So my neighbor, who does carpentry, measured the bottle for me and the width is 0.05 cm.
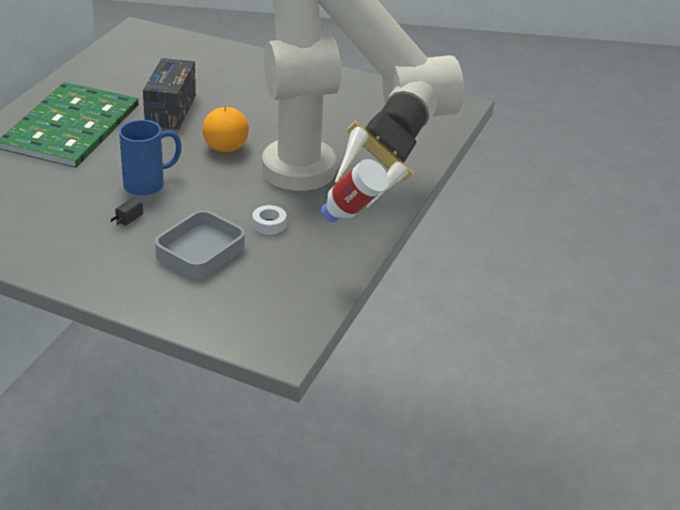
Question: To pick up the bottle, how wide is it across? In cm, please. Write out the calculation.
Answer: 0.05 cm can't be right, so I'll go by the picture.
Depth ≈ 157.2 cm
Endpoints: (342, 179), (365, 205)
Span in pixels = √((365 - 342)² + (205 - 179)²) = 35 px
Focal length ≈ 1130 px
Real span = depth · span in pixels / focal length = 157.2 · 35 / 1130 = 4.9 cm
